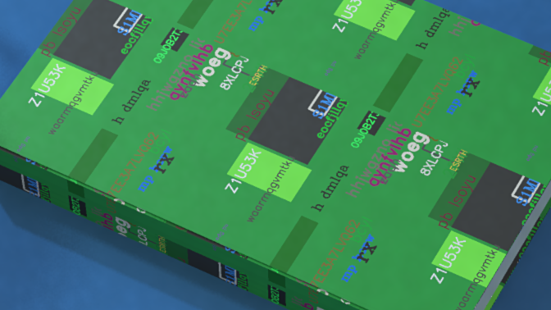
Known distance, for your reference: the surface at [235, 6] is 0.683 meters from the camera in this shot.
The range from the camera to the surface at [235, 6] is 0.683 meters.
